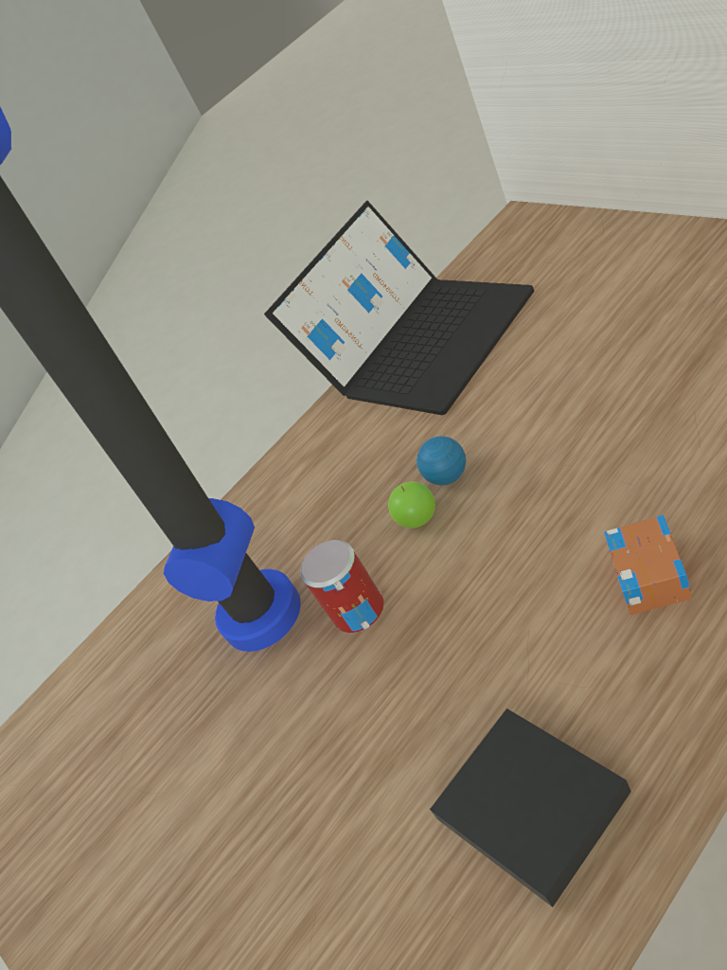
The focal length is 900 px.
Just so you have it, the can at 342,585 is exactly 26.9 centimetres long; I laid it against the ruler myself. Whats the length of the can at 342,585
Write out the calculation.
Physical span = 26.9 cm (from the question)
No estimate is needed, so the answer is 26.9 cm.
